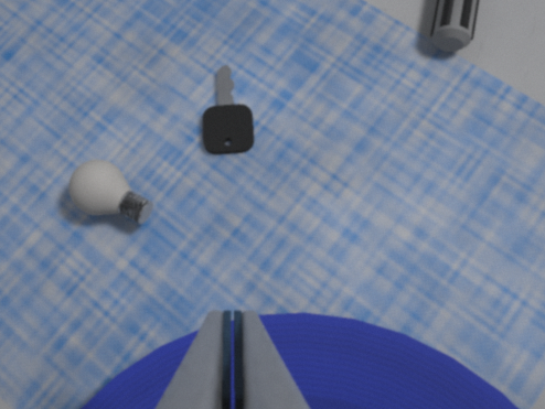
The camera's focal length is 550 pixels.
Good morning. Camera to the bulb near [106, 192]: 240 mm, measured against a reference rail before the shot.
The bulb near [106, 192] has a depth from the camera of 240 mm.
